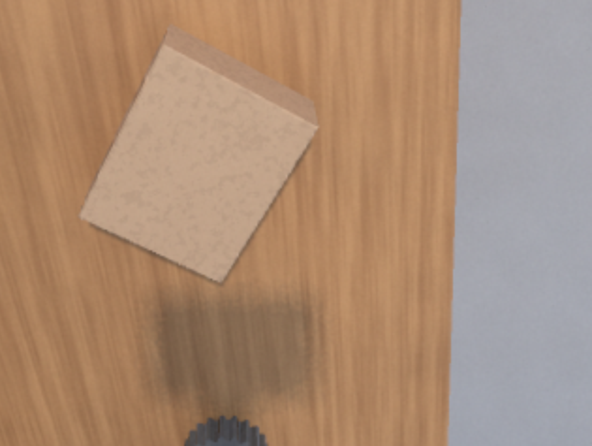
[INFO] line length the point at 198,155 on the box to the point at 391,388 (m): 0.154
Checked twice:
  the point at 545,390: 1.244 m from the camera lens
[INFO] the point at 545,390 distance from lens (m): 1.244
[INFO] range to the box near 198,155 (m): 0.282
